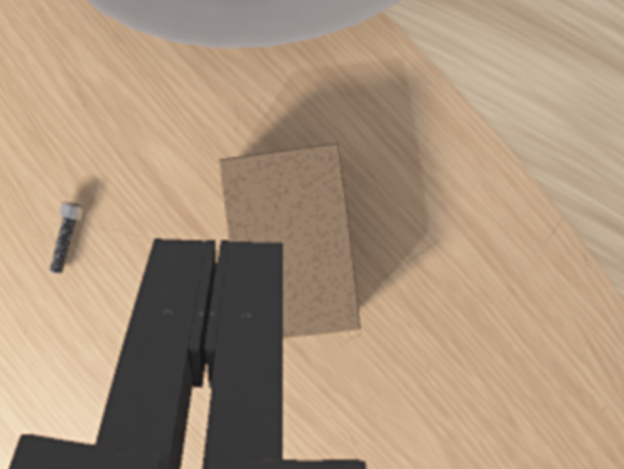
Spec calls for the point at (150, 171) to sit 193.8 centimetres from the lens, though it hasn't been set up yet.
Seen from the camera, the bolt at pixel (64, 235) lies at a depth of 23.6 centimetres.
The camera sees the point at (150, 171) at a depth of 24.2 centimetres.
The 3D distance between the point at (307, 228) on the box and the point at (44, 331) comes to 15.8 centimetres.
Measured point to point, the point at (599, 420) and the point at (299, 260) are 19.7 centimetres apart.
